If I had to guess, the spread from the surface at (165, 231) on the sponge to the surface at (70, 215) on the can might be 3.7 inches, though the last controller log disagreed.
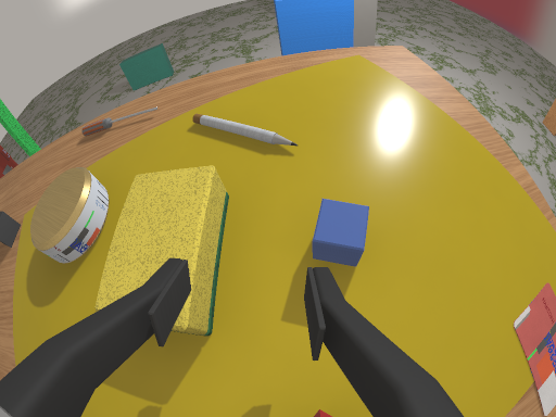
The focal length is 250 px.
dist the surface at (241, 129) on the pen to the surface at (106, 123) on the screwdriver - 7.8 inches.
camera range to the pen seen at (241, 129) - 7.9 inches.
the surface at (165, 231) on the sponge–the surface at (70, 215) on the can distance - 3.8 inches.
